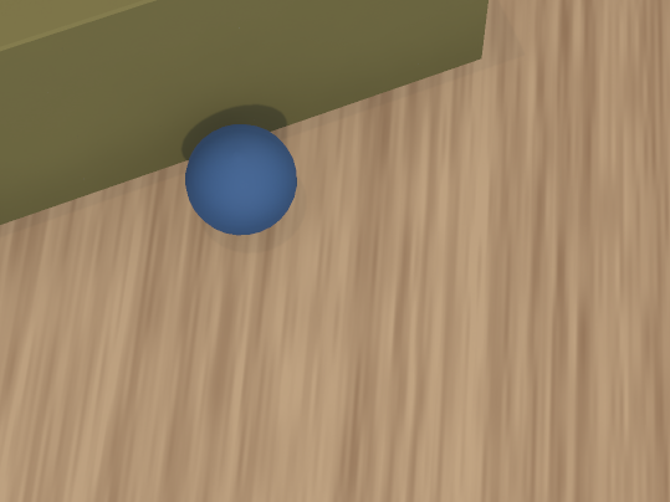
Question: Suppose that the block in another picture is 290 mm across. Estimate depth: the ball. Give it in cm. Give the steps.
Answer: Physical span ≈ 3.4 cm
Opposite edges: (185, 179), (296, 179)
Span in pixels = 296 − 185 = 111 px
Focal length ≈ 1520 px
Distance = focal length × physical span / span in pixels = 1520 × 3.4 / 111 = 46.6 cm
